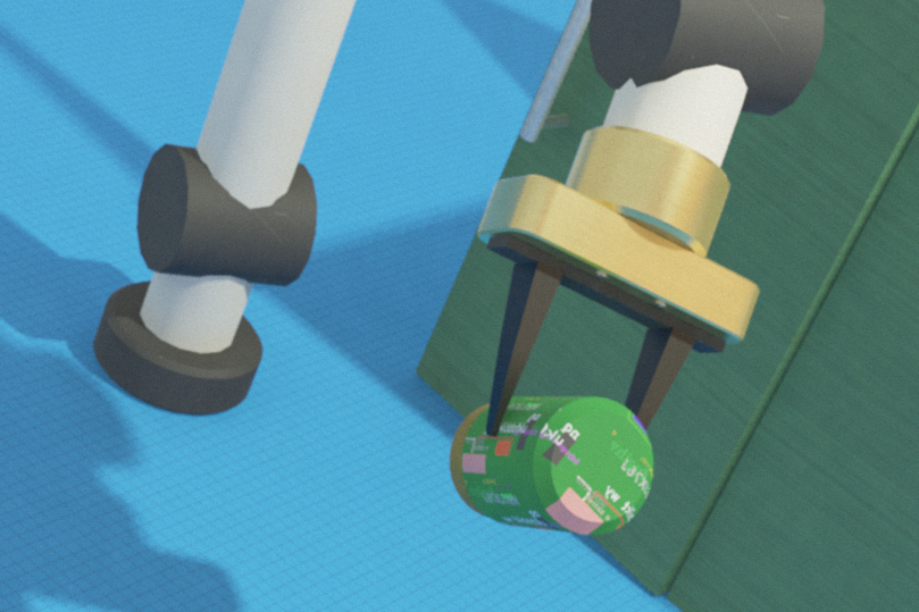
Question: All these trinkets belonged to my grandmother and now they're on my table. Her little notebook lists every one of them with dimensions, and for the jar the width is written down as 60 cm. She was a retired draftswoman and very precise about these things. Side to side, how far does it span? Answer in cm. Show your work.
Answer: 60 cm can't be right, so I'll go by the picture.
Distance ~ 103.2 cm
Edges: (549, 529), (552, 396)
Apparent size = sqrt((552 - 549)**2 + (529 - 396)**2) = 133 px
Focal length ~ 2300 px
True size = distance * apparent size / focal length = 103.2 * 133 / 2300 = 6.0 cm
